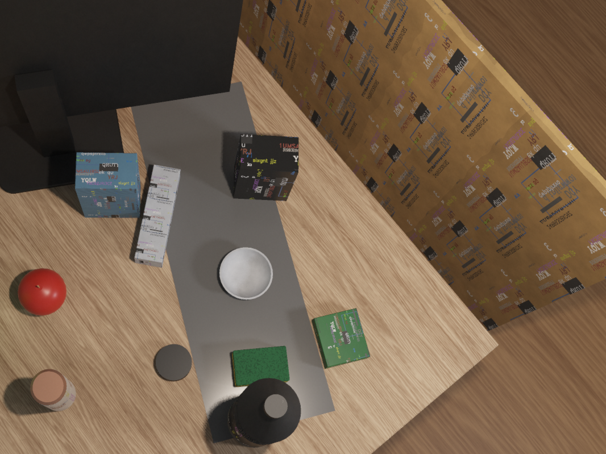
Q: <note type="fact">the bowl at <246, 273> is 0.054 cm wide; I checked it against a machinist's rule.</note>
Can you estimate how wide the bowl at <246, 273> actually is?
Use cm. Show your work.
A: 0.054 cm can't be right, so I'll go by the picture.
Depth ≈ 144.5 cm
Edge pixels: (227, 291), (264, 255)
Span in the image = √((264 − 227)² + (291 − 255)²) = 52 px
Focal length ≈ 850 px
Actual span = depth × span in the image ÷ focal length = 144.5 × 52 ÷ 850 = 8.8 cm
